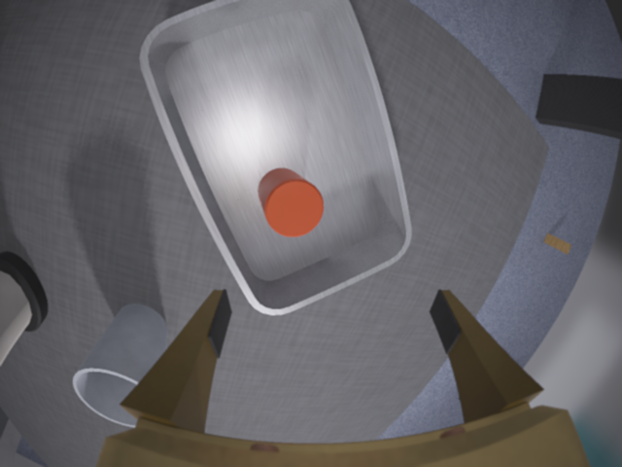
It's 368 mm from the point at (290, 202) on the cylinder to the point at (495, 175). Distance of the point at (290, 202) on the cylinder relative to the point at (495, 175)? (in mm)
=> 368 mm
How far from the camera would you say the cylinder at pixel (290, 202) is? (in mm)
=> 212 mm
